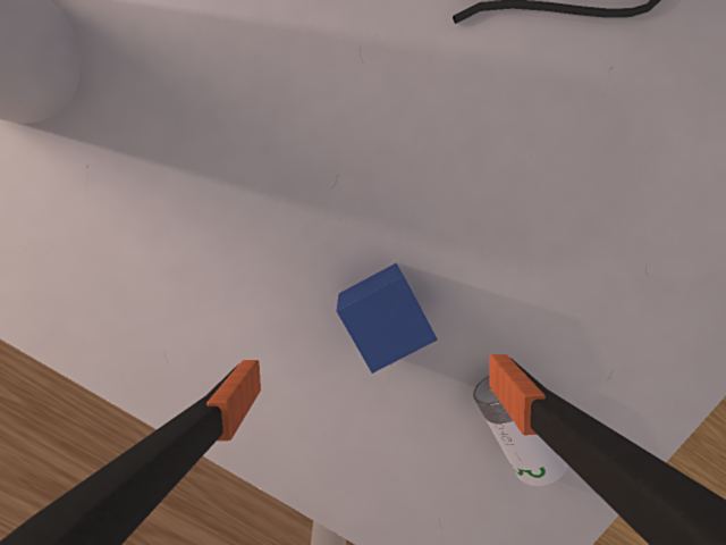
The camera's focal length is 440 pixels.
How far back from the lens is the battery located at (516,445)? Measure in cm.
25.4 centimeters

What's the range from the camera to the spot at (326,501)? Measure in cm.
29.3 centimeters

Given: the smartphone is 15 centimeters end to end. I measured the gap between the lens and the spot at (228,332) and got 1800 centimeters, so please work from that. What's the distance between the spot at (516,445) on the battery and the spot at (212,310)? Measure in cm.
19.6 centimeters

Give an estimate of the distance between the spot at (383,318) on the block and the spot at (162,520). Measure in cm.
38.2 centimeters

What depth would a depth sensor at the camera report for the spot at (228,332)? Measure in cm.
That 1800 centimeters doesn't fit this picture. I'd estimate 26.9 centimeters.

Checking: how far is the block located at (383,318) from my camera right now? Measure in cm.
22.9 centimeters

